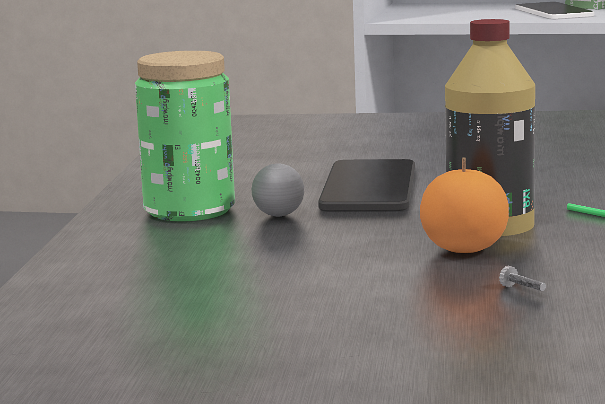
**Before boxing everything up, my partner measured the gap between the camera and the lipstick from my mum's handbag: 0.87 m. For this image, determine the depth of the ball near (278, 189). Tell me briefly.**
In camera coordinates, the ball near (278, 189) has a depth of 1.12 m.

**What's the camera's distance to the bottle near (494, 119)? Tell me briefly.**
The range from the camera to the bottle near (494, 119) is 1.041 m.

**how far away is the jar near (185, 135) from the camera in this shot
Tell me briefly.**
The z-distance from the camera to the jar near (185, 135) is 1.117 m.

